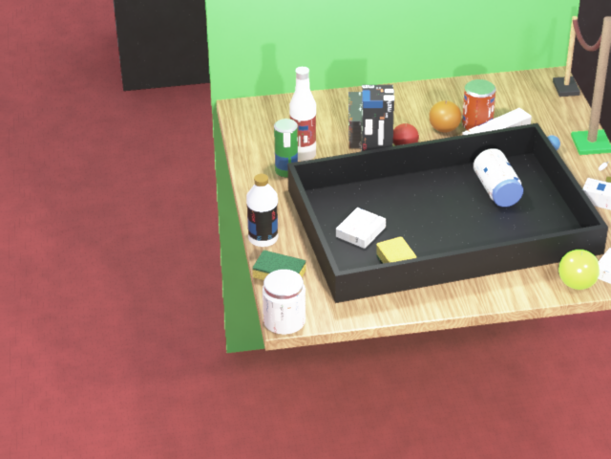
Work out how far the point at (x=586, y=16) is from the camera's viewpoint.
4.43m

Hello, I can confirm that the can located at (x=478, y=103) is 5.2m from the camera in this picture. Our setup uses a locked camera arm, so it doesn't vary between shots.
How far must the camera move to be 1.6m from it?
3.6m

